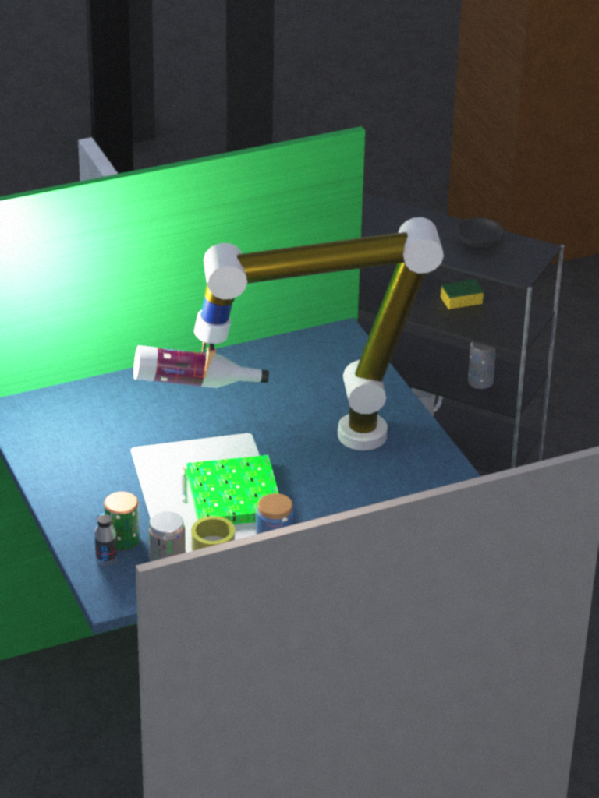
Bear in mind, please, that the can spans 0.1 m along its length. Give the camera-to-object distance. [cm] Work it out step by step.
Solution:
Actual size: about 10.0 cm (your figure)
Opposite edges: (121, 492), (123, 549)
Size in pixels = sqrt((123 - 121)^2 + (549 - 492)^2) = 57 px
Focal length: about 2190 px
Depth = focal length * actual size / size in pixels = 2190 * 10.0 / 57 = 384.2 cm
